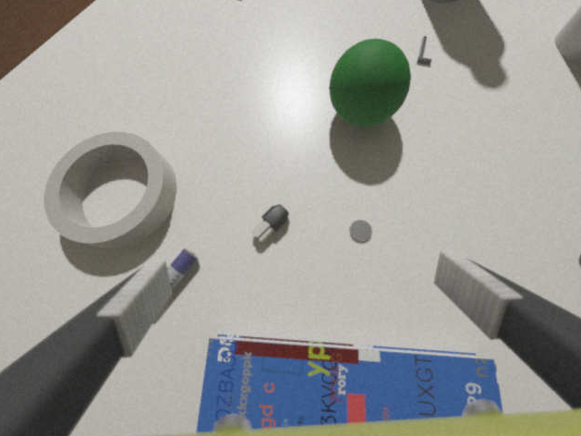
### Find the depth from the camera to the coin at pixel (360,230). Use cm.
21.6 cm

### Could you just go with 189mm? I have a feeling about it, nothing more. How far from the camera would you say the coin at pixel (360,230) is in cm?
21.6 cm

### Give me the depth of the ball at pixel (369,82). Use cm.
19 cm

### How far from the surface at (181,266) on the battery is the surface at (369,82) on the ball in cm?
20.2 cm

